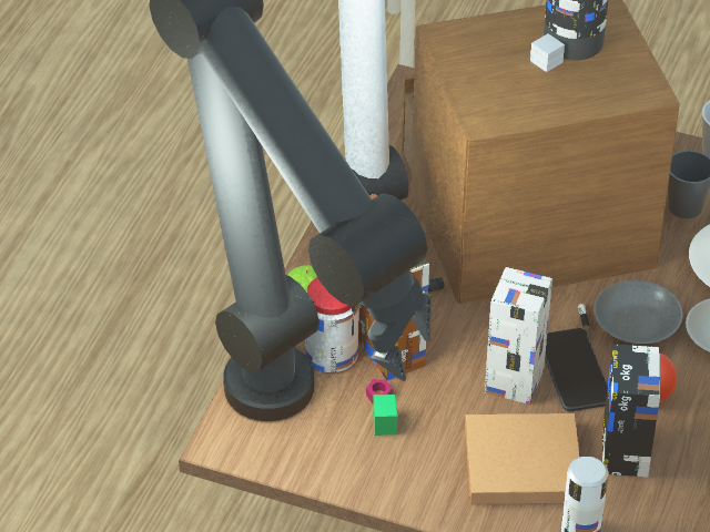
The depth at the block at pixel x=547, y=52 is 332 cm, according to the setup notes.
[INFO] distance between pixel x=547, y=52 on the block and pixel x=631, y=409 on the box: 54 cm
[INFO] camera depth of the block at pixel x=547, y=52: 332 cm
